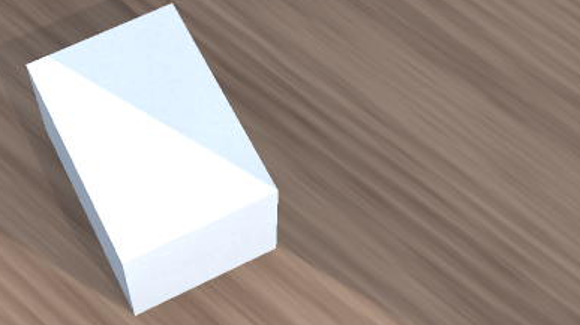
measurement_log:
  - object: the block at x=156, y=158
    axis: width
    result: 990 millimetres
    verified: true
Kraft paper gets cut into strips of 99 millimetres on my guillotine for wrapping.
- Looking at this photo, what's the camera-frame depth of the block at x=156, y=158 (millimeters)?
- 202 millimetres
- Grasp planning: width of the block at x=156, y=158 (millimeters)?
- 990 millimetres can't be right. It looks like about 27 millimetres.
